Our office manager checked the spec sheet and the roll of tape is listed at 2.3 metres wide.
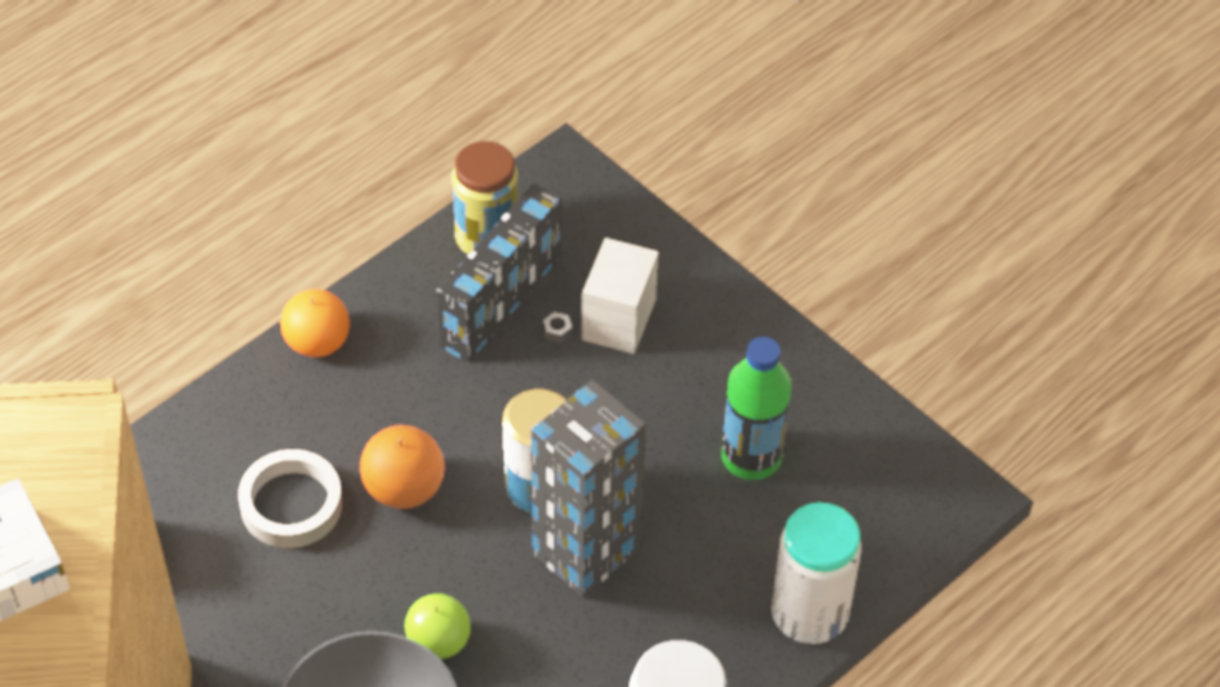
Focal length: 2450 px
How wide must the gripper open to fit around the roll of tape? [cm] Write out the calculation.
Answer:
2.3 metres can't be right, so I'll go by the picture.
Depth ≈ 235.2 cm
Opposite edges: (240, 506), (339, 491)
Apparent size = √((339 - 240)² + (506 - 491)²) = 100 px
Physical size = depth × apparent size / focal length = 235.2 × 100 / 2450 = 9.6 cm
